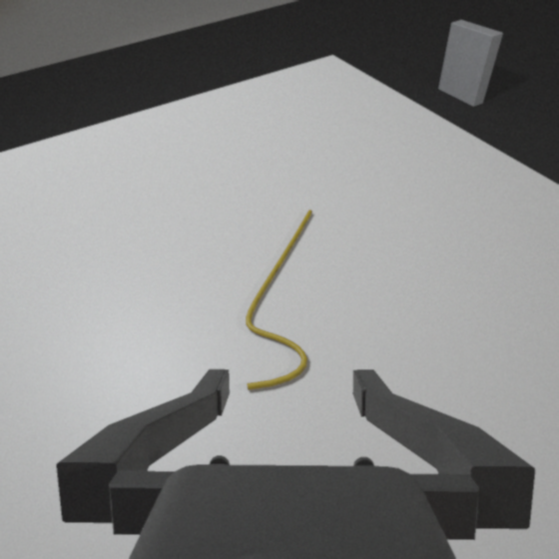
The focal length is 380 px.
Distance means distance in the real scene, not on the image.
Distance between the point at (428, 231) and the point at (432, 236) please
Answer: Roughly 0.009 m
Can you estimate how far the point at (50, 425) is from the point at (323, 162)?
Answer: Roughly 0.445 m
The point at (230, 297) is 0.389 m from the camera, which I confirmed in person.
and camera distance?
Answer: 0.389 m
